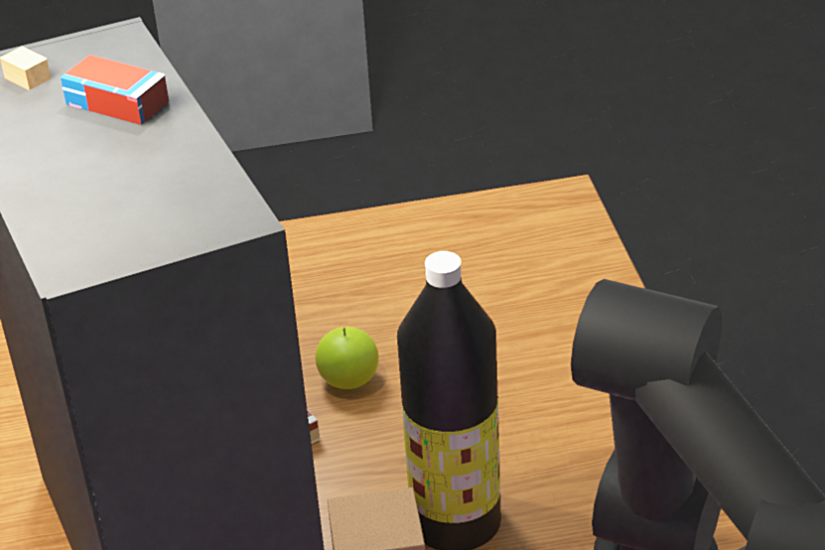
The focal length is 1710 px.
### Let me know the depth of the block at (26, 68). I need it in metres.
1.38

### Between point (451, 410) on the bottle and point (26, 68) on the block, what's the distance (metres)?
0.46

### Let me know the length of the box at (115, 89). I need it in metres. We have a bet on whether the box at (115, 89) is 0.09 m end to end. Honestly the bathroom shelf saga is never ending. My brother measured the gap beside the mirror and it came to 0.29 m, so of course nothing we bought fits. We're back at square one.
0.08

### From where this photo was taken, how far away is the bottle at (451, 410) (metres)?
1.51

